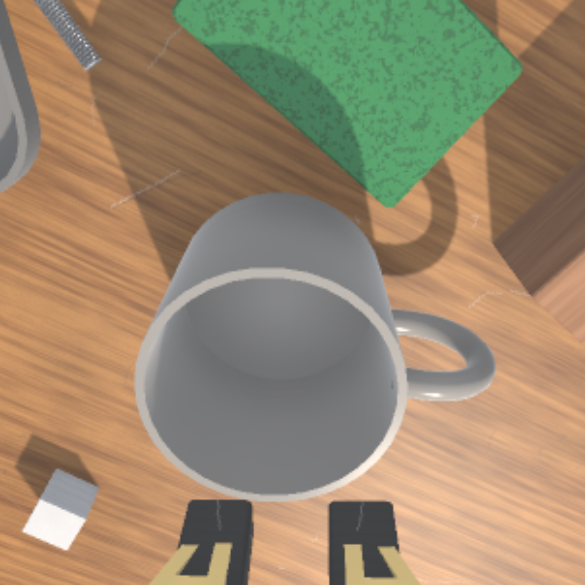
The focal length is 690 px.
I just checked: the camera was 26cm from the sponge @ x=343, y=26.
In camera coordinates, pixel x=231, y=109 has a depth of 31cm.
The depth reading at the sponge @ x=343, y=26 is 26cm.
